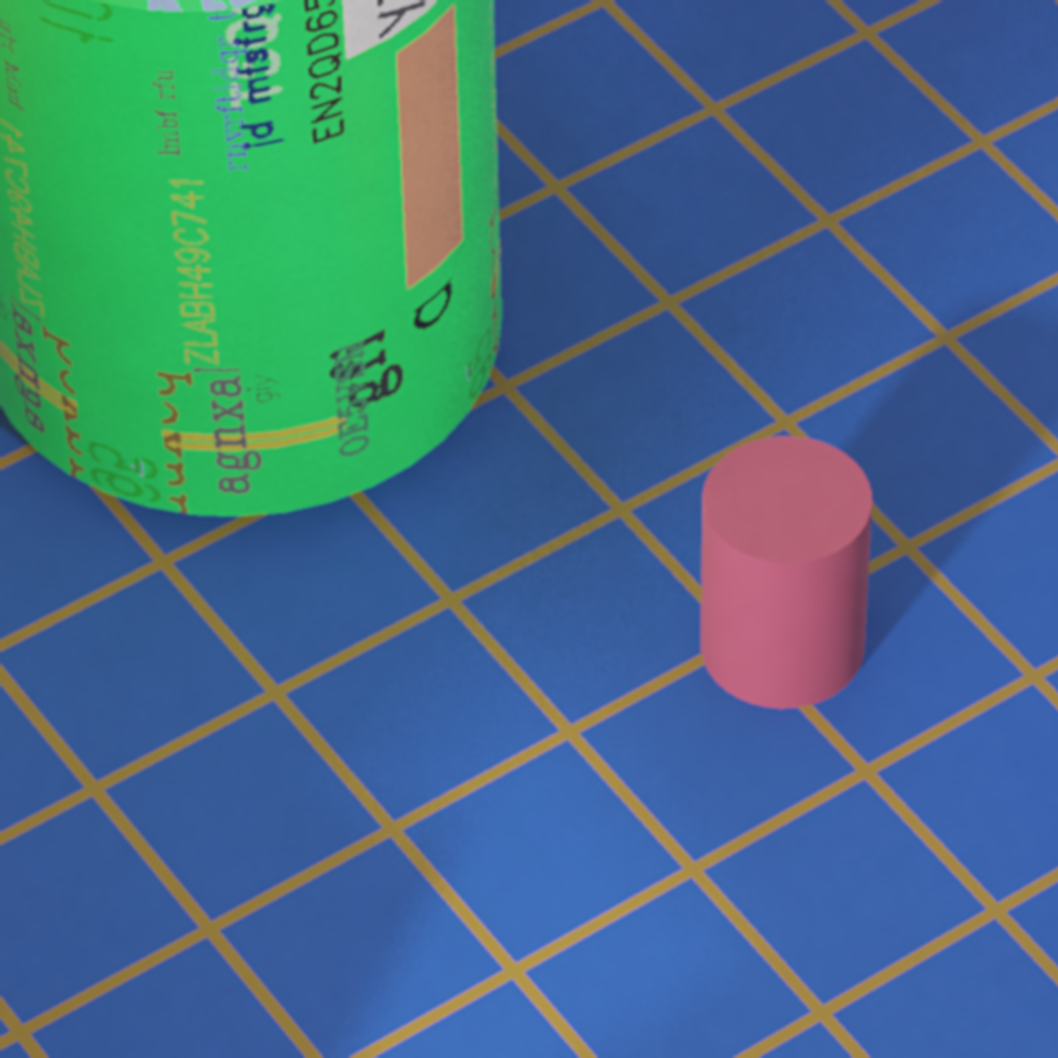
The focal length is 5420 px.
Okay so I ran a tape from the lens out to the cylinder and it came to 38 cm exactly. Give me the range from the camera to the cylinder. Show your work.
Distance from the camera = 38.0 cm, as given
No estimate is needed, so the answer is 38.0 cm.
